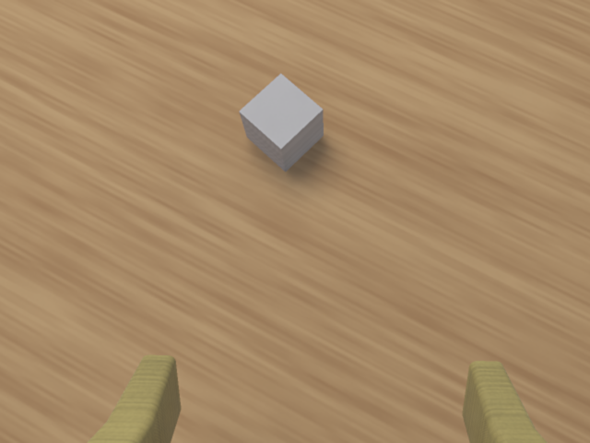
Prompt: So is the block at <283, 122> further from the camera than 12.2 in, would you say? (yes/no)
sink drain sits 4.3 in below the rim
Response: No.

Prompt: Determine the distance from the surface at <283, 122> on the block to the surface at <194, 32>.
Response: 2.6 in.

